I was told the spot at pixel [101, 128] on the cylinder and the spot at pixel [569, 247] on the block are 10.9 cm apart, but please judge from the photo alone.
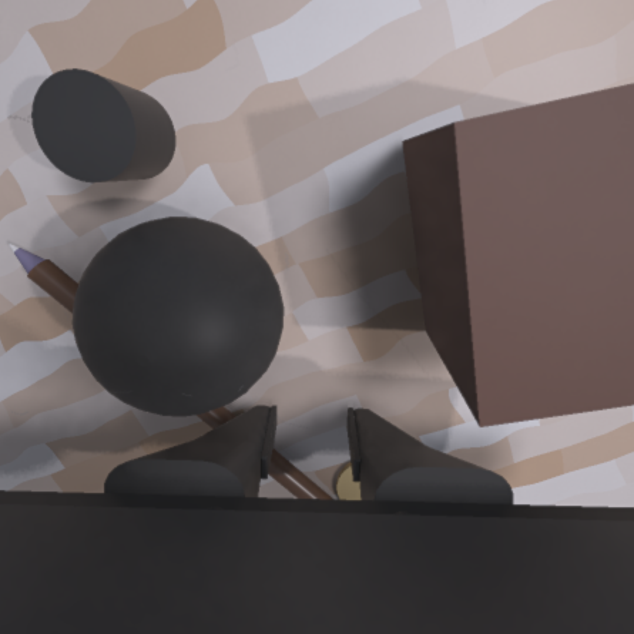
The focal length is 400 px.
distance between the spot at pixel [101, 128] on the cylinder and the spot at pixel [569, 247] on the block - 8.8 cm.
